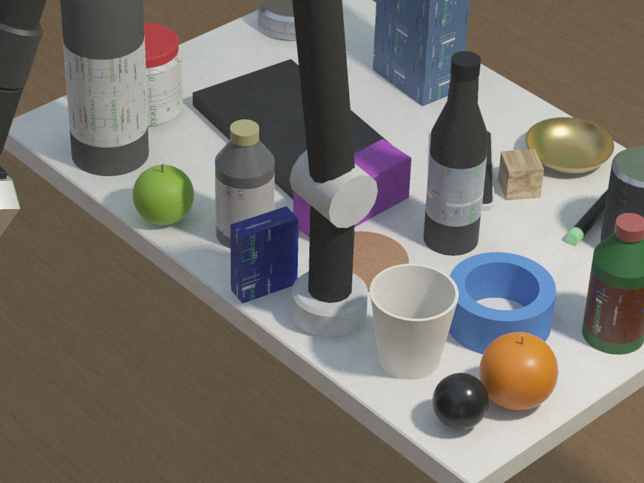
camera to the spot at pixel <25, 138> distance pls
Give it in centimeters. Roughly 215 centimetres
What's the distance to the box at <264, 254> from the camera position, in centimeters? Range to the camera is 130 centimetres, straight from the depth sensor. 130 centimetres
